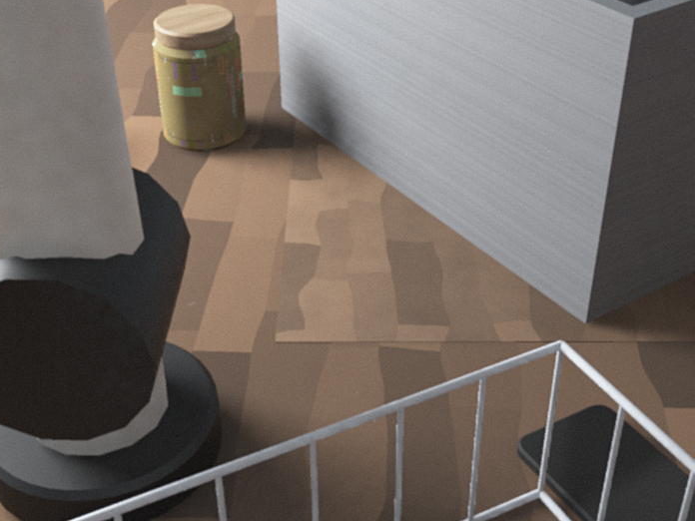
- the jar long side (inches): 4.9
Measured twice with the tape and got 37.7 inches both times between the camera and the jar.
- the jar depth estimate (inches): 37.7
